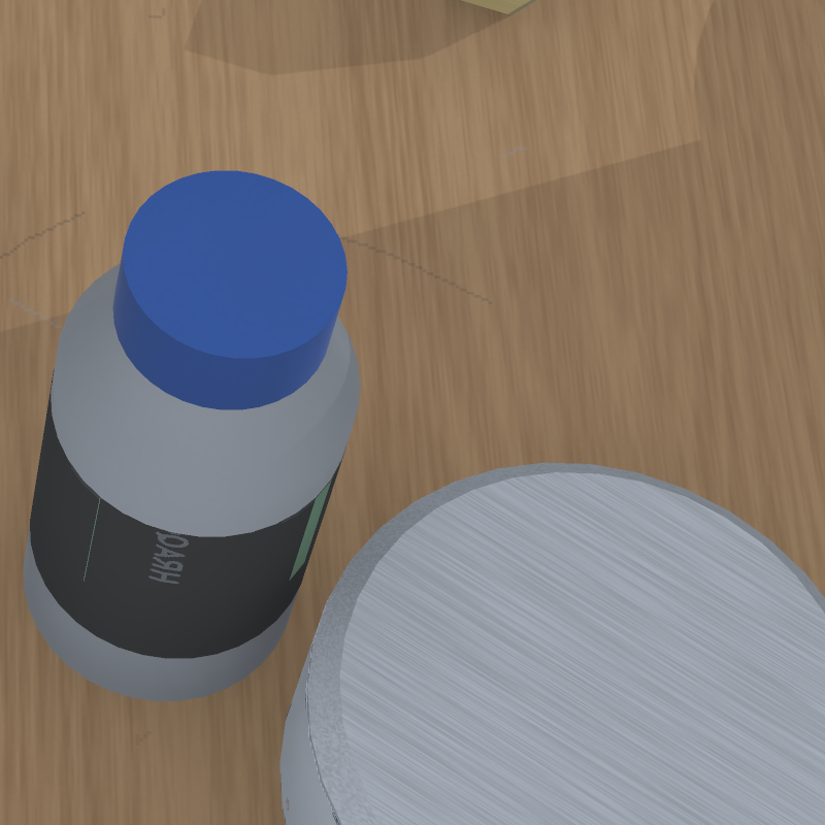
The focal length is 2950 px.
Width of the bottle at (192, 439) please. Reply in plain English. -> About 42mm.
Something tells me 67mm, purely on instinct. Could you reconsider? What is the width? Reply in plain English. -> Looks like 42mm.
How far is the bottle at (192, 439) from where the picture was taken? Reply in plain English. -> Somewhere near 398mm.
